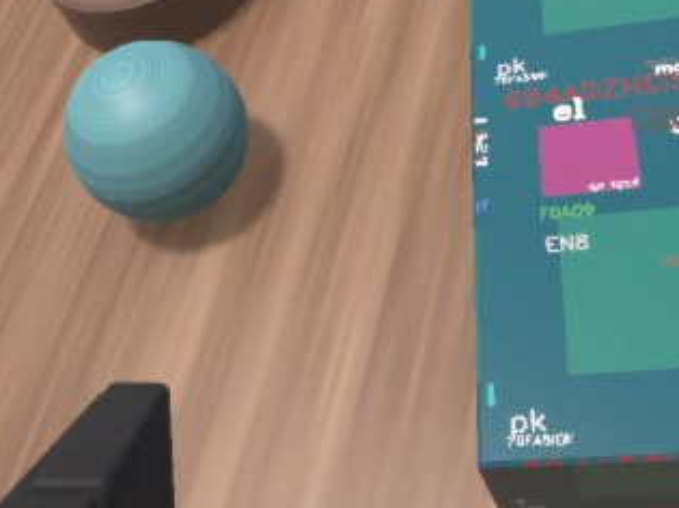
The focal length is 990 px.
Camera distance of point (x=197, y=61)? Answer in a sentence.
Relative to the camera, point (x=197, y=61) sits at a depth of 0.209 metres.
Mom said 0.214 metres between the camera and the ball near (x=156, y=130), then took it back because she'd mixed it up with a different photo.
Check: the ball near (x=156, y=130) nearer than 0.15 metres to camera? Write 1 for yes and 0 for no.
0
